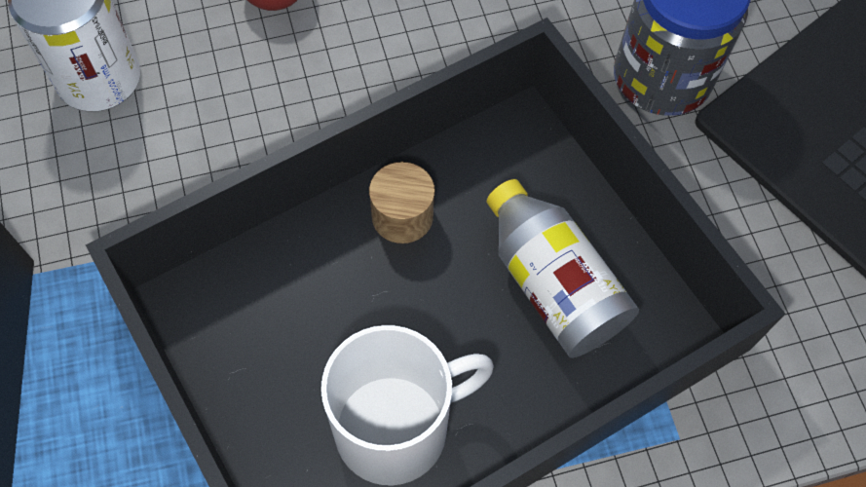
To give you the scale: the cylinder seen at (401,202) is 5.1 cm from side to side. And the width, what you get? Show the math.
True size: about 5.1 cm (your figure)
Answer: 5.1 cm
